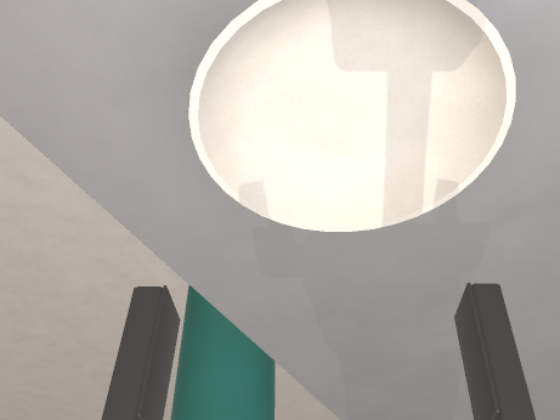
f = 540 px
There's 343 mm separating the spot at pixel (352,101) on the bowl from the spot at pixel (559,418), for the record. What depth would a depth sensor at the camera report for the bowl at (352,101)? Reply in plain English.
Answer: 170 mm from the camera.
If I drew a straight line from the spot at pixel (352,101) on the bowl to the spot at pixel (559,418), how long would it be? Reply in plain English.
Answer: I'll go with the given 343 mm.
